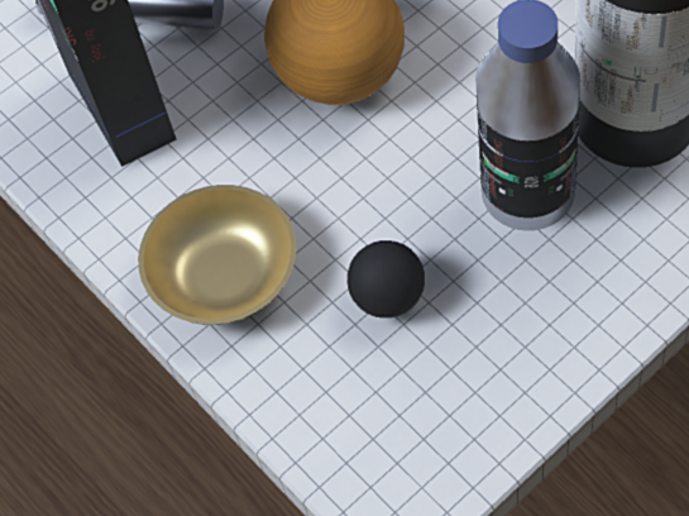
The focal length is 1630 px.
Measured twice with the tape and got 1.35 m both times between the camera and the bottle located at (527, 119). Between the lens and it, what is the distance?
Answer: 1.35 m.
